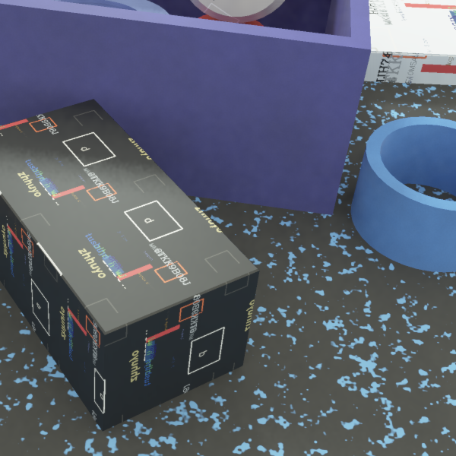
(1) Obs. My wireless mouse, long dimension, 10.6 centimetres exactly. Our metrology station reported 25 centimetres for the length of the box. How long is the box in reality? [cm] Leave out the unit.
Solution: 25
